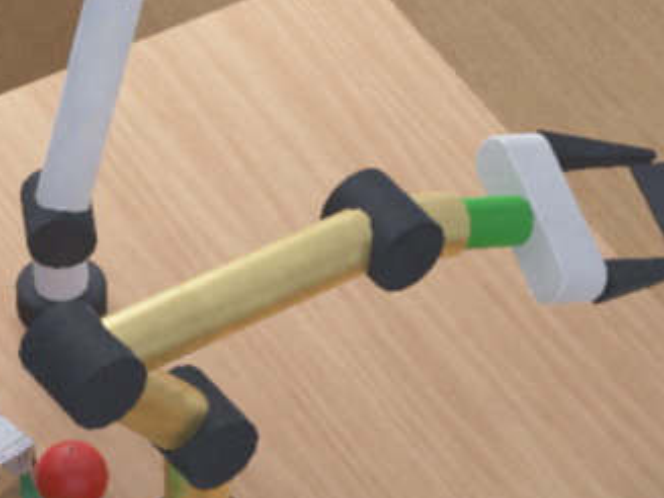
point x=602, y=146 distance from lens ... 4.04 m
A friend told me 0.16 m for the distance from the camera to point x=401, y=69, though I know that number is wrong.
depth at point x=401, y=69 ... 4.35 m
